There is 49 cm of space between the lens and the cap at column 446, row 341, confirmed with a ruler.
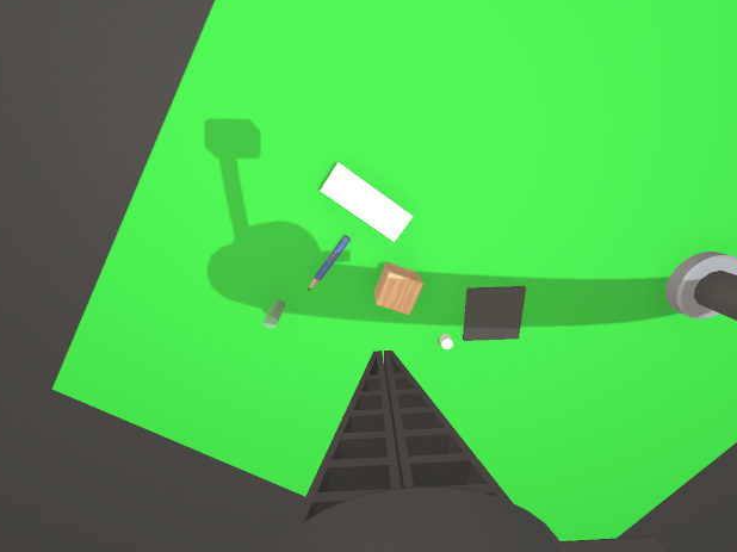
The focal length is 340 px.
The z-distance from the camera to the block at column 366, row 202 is 41 cm.
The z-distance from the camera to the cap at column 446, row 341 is 49 cm.
